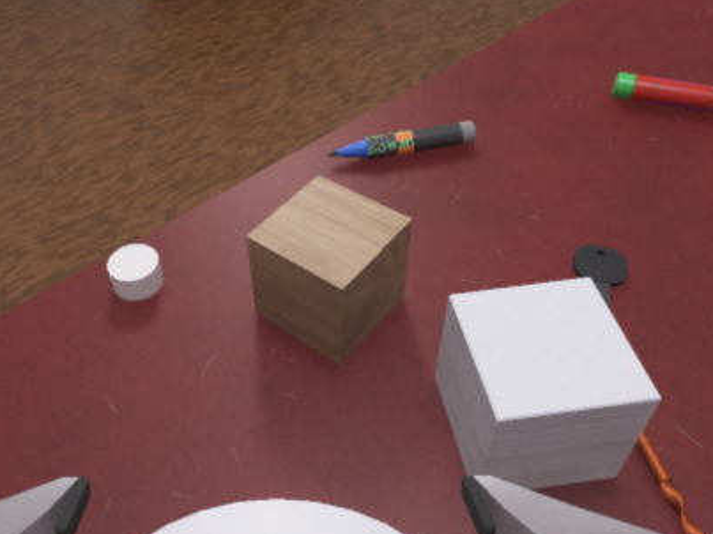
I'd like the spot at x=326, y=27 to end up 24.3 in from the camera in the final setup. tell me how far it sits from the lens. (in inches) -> ~87.3 in.
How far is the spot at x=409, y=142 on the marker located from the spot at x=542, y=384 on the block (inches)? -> ~8.1 in.
